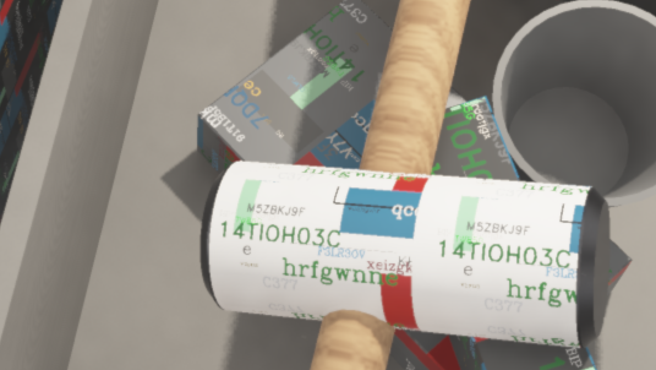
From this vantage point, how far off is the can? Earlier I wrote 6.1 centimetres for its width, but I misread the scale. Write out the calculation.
True size ≈ 5.1 cm
Edge pixels: (399, 328), (410, 174)
Size in the image = √((410 − 399)² + (328 − 174)²) = 154 px
Focal length ≈ 1640 px
Depth = focal length × true size ÷ size in the image = 1640 × 5.1 ÷ 154 = 54.3 cm
